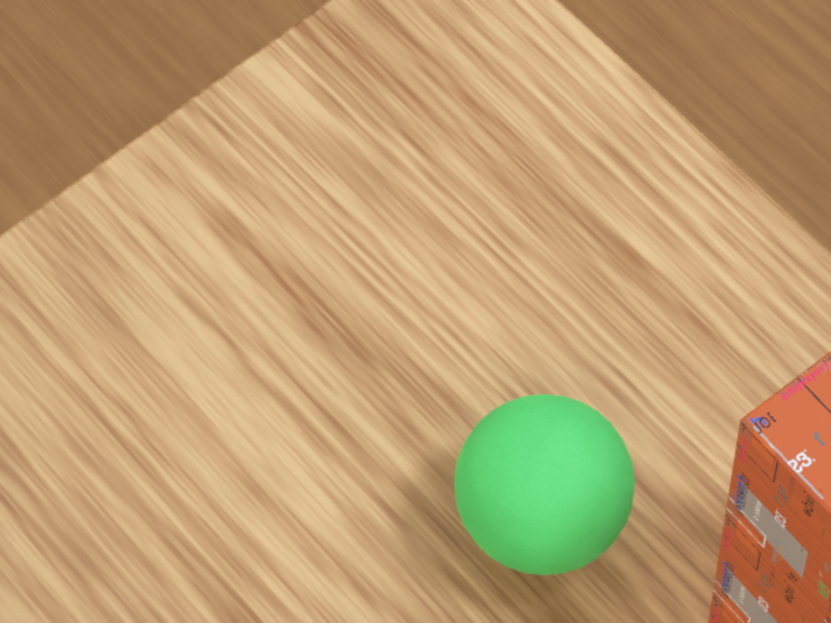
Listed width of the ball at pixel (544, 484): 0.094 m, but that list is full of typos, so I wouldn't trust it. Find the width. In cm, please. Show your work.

Distance ≈ 87.4 cm
Edges: (455, 484), (634, 484)
Size in pixels = 634 − 455 = 179 px
Focal length ≈ 2820 px
True size = distance × size in pixels ÷ focal length = 87.4 × 179 ÷ 2820 = 5.5 cm
